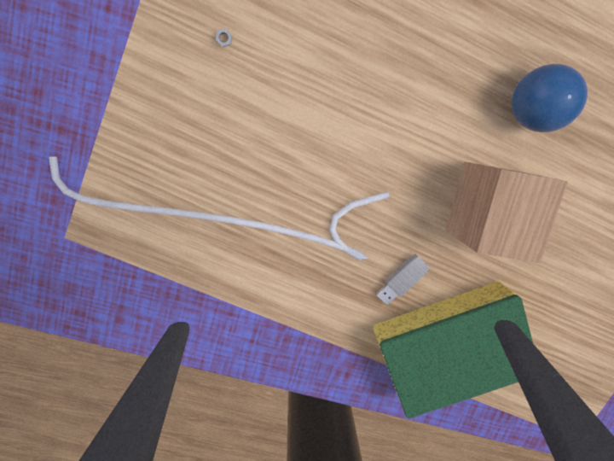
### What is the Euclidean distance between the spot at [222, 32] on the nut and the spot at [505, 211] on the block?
21.4 cm

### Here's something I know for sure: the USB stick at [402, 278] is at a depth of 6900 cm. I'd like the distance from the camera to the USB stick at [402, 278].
About 30.7 cm, going by the photo. Is 6900 cm a typo?

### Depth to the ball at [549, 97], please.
24.6 cm

